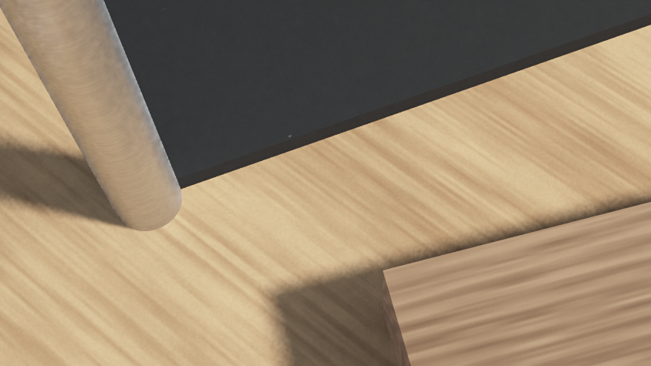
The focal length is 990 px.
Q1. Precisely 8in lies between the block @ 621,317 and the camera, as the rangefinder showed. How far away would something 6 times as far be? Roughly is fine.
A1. 48in.

